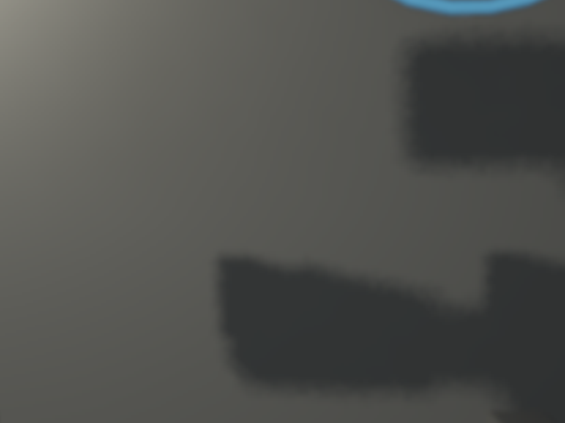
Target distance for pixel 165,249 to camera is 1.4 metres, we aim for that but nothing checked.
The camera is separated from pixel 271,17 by 0.169 metres.
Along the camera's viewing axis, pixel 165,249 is 0.186 metres out.
